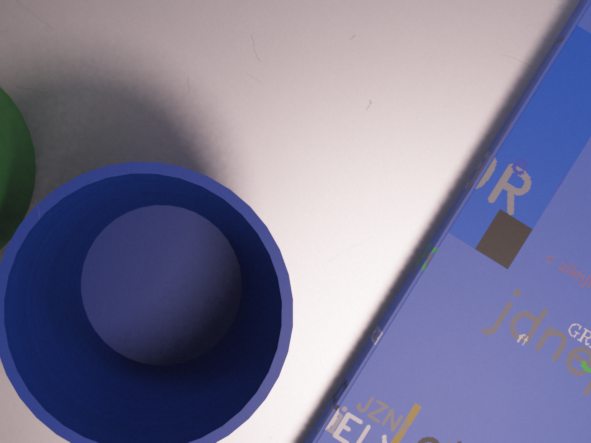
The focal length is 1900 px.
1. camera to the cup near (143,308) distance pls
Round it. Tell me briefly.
57 cm or so.
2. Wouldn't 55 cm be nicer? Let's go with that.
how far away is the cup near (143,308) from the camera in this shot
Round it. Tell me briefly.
Looks like 57 cm.
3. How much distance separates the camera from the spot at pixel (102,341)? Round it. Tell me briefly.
Looks like 57 cm.
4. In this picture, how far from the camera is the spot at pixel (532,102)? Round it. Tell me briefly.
It's roughly 55 cm from the lens.
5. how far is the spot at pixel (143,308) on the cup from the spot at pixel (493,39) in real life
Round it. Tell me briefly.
About 13 cm apart.
